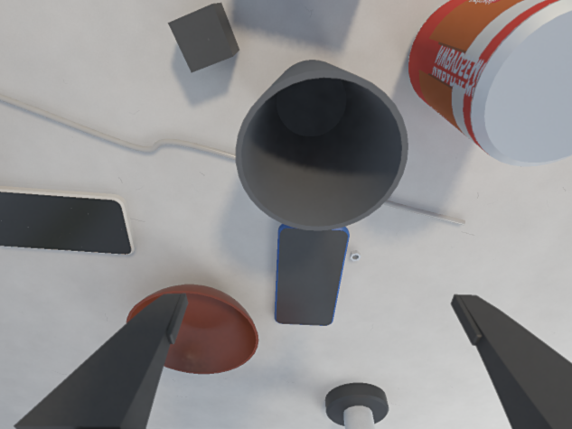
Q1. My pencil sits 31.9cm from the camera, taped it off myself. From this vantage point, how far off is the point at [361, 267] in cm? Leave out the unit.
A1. 35

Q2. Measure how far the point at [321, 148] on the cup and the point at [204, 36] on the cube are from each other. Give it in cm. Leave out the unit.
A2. 10.7

